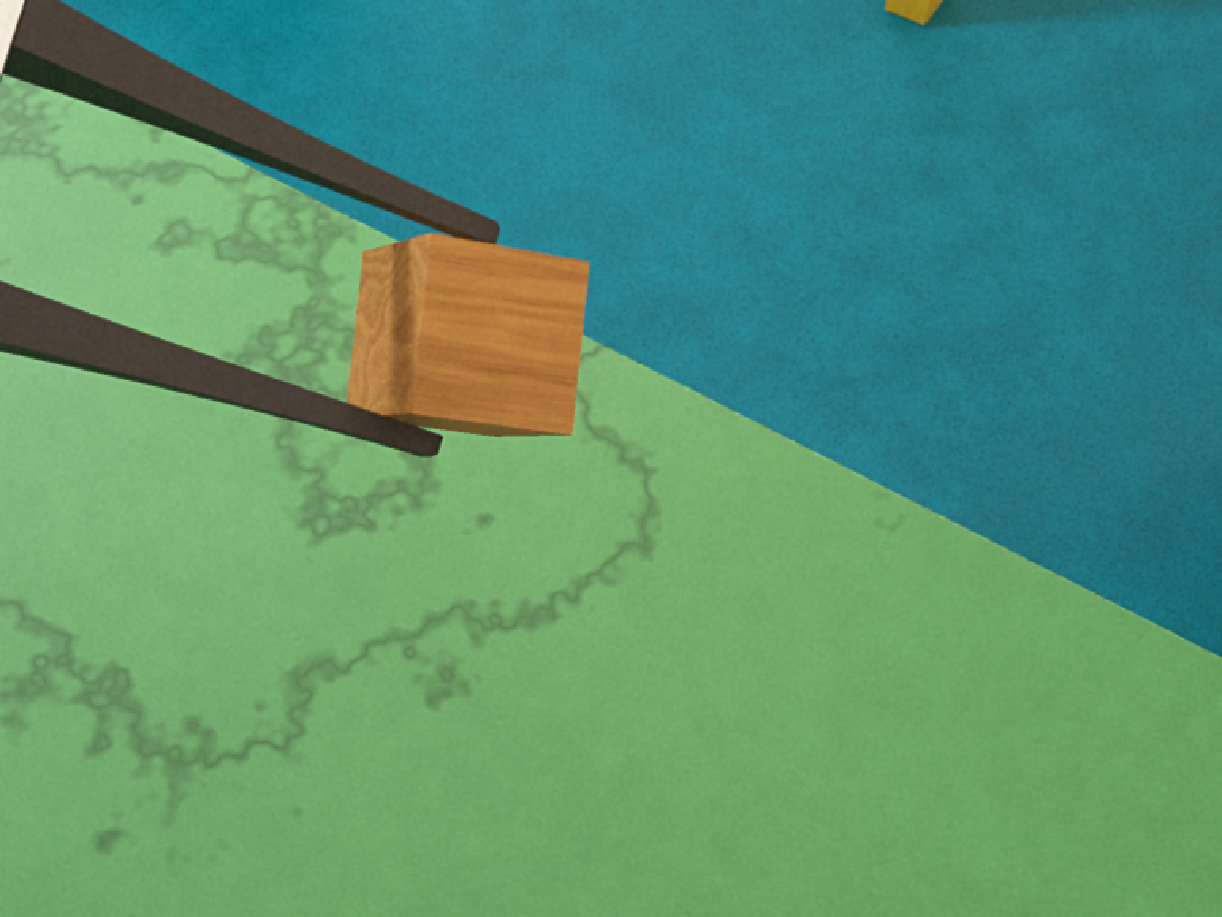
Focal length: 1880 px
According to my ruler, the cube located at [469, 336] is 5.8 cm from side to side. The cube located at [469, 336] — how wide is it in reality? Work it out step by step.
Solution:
Actual span = 5.8 cm (given)
There's nothing to calculate: the width is 5.8 cm.
